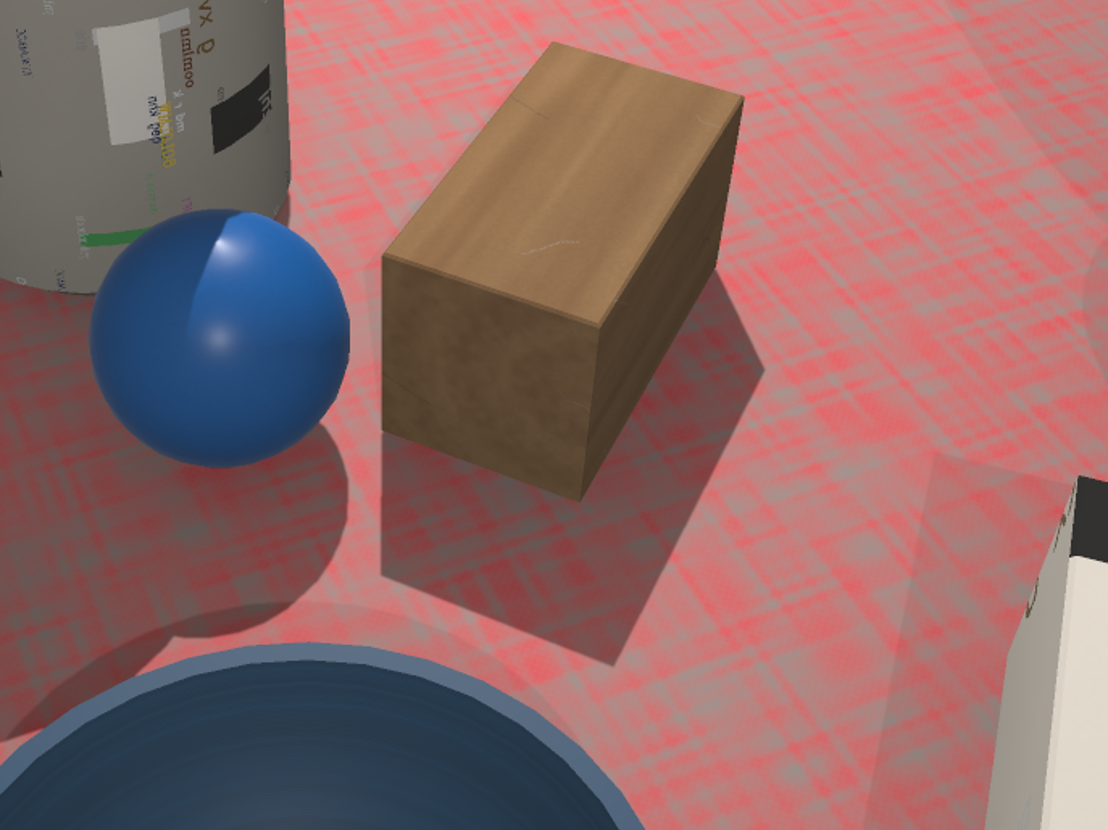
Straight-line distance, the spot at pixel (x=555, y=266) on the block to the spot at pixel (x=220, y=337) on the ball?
Estimated: 5.4 centimeters.

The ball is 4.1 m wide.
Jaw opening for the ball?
Roughly 4.1 centimeters. The 4.1 m figure must have the wrong number or unit.

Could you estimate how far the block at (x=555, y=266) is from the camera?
Depth: 28.2 centimeters.

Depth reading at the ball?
About 27.4 centimeters from the camera.

